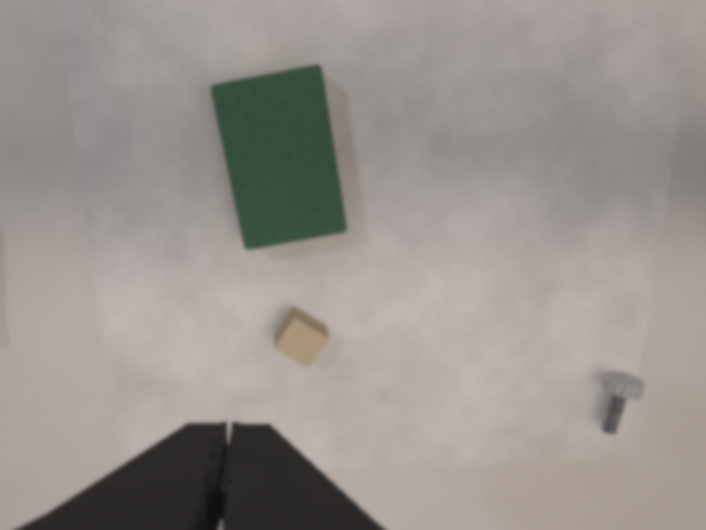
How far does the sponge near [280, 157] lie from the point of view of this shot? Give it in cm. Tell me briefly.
Looks like 32.3 centimetres.
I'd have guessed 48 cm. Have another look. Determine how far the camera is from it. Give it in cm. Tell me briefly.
Depth: 32.3 centimetres.
